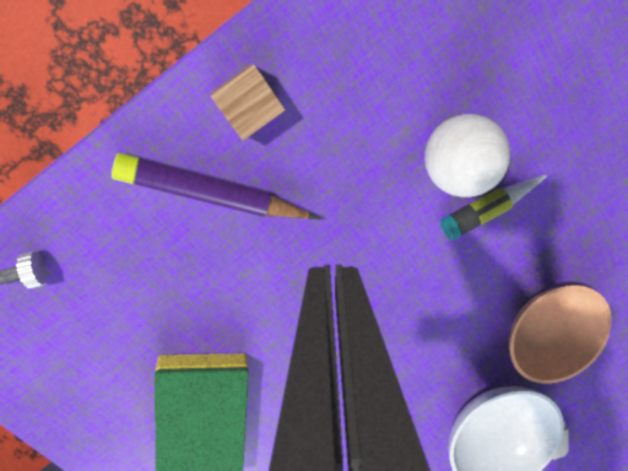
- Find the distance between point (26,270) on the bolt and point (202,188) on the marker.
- 126 millimeters
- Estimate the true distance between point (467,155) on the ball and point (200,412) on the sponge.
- 269 millimeters
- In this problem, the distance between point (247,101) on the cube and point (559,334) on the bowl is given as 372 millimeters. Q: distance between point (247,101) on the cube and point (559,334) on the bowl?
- 372 millimeters
